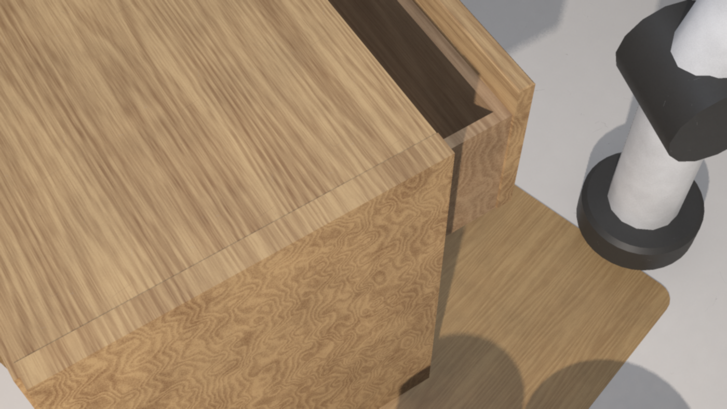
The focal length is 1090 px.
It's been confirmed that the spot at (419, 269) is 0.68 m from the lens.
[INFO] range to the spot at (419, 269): 0.68 m
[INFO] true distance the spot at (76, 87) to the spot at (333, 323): 0.21 m
